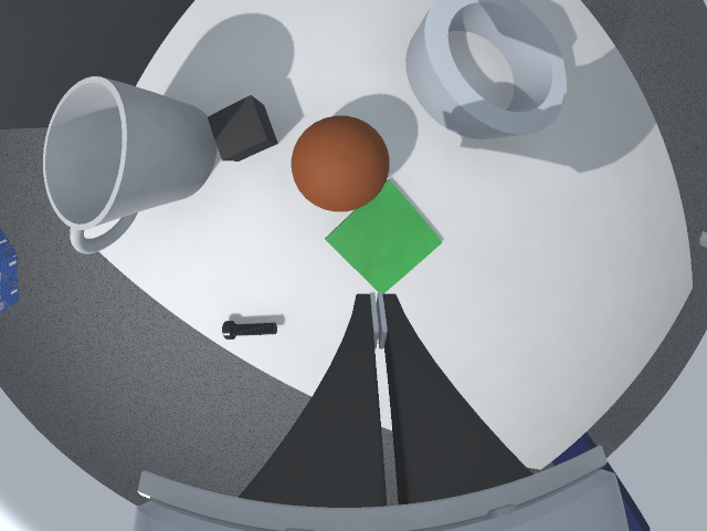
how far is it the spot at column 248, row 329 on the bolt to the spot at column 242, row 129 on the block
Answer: about 15 centimetres
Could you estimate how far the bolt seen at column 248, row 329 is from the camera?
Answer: about 21 centimetres
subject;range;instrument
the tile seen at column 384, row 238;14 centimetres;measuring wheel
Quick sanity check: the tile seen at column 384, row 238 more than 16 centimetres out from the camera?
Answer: no
